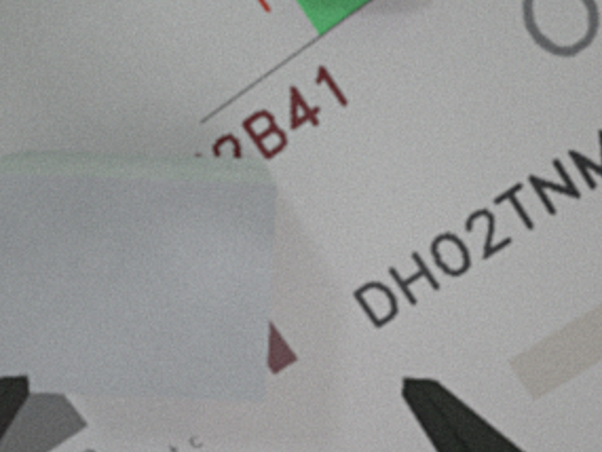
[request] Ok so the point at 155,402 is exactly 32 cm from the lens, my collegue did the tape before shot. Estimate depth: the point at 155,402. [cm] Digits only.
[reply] 32
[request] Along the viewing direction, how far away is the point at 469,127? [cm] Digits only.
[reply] 31.2
